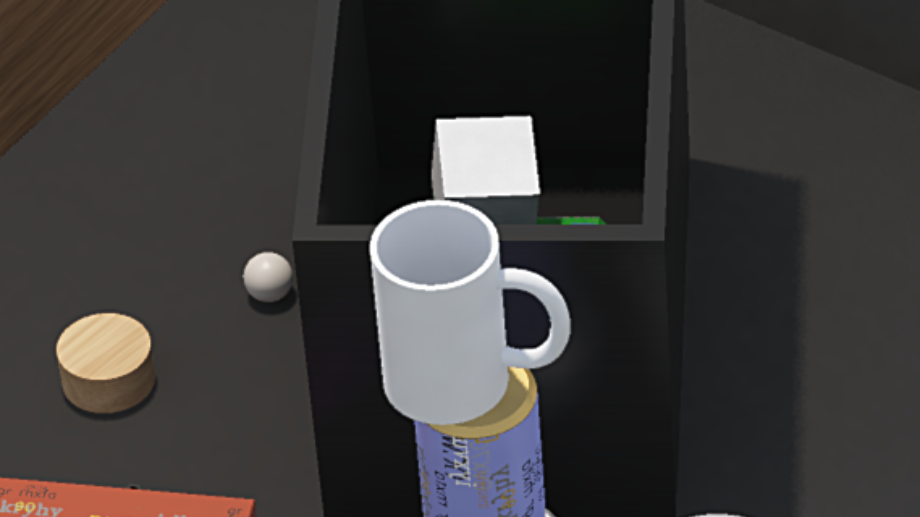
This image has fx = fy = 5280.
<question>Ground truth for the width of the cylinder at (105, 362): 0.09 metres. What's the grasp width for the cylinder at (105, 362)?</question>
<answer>0.09 metres.</answer>
